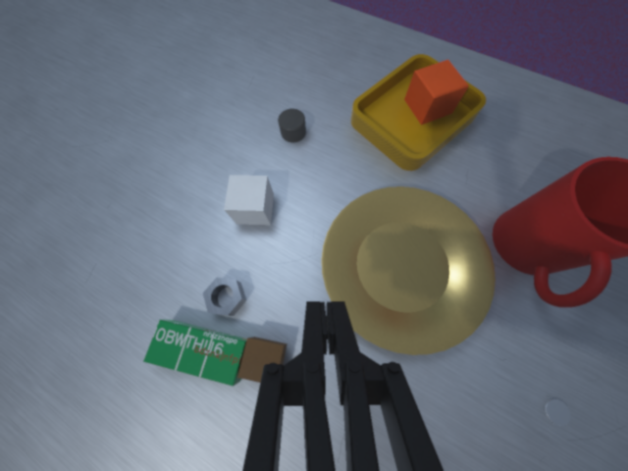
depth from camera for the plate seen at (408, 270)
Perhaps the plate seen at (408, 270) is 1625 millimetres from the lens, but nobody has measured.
Estimated at 256 millimetres.
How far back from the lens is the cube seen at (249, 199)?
249 millimetres or so.
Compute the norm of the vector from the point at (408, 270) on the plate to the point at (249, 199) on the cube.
They're about 166 millimetres apart.
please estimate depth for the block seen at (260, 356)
218 millimetres or so.
